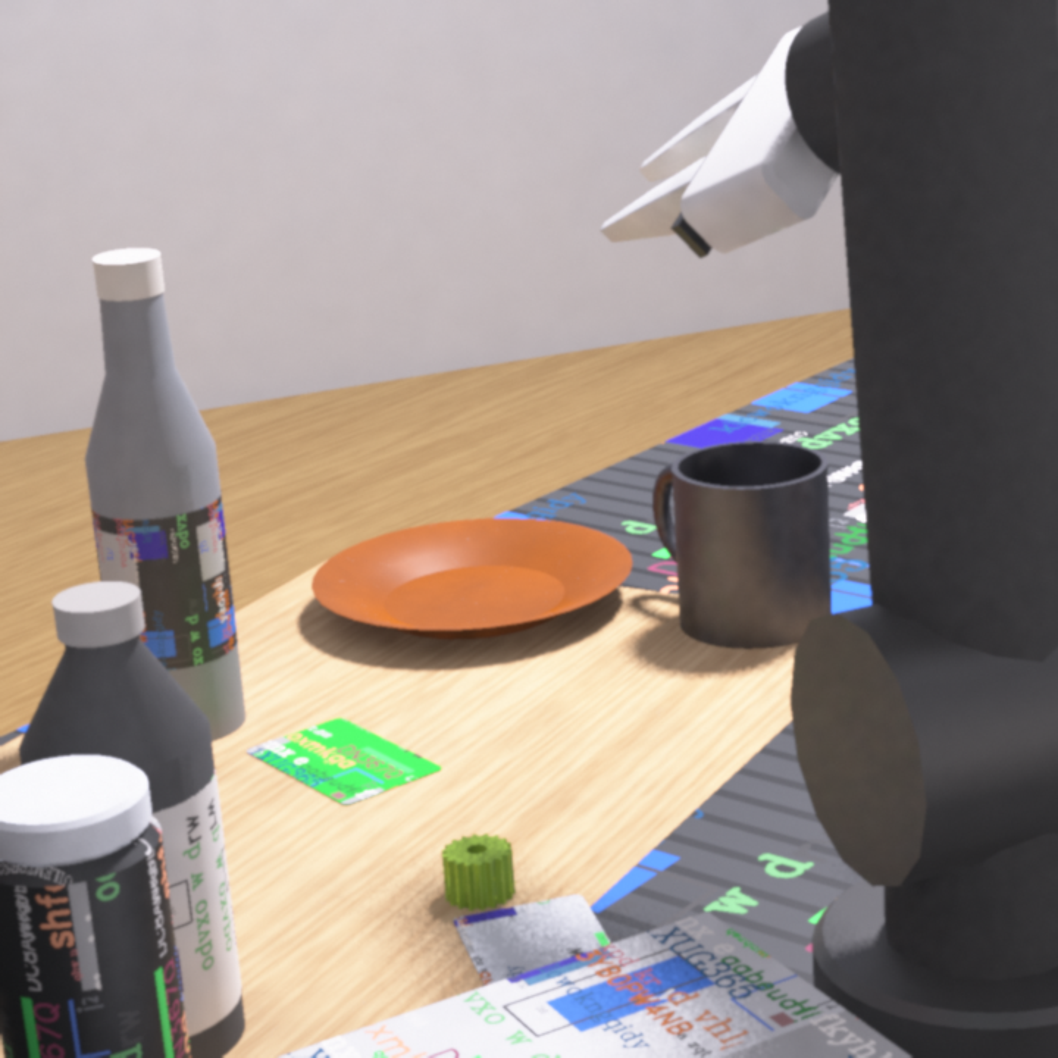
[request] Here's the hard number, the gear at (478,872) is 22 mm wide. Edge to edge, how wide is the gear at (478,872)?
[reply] The span of the gear at (478,872) from edge to edge is 22 mm.
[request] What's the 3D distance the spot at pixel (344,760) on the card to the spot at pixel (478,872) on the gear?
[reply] The 3D distance between the spot at pixel (344,760) on the card and the spot at pixel (478,872) on the gear comes to 134 mm.
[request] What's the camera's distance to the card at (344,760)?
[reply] The card at (344,760) is at a depth of 900 mm.
